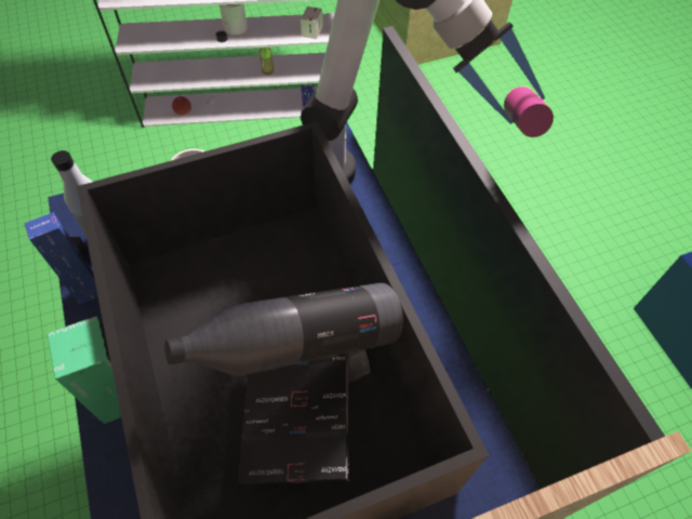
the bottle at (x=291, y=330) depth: 726mm
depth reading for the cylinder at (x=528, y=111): 859mm
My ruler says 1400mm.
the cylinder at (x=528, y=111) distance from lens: 1400mm
